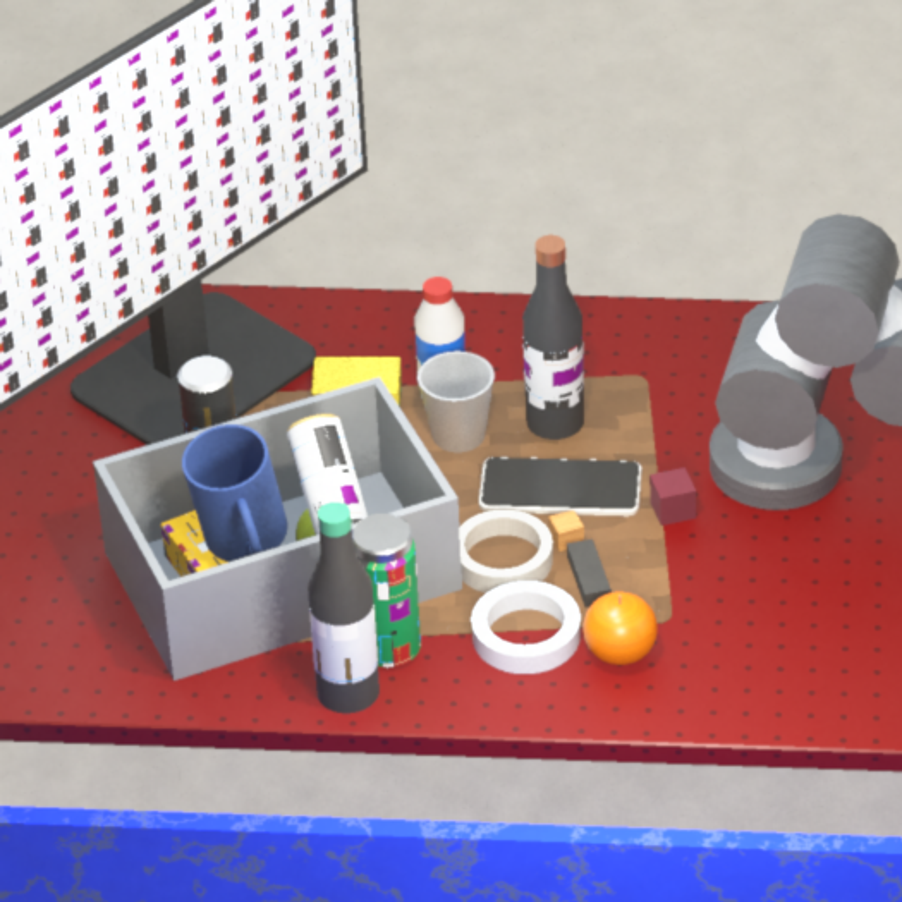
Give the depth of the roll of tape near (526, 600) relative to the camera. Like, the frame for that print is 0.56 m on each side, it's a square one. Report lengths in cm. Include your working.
True size ≈ 10.3 cm
Edges: (473, 627), (579, 627)
Size in the image = 579 - 473 = 106 px
Focal length ≈ 3950 px
Distance from the camera = focal length × true size / size in the image = 3950 × 10.3 / 106 = 383.8 cm
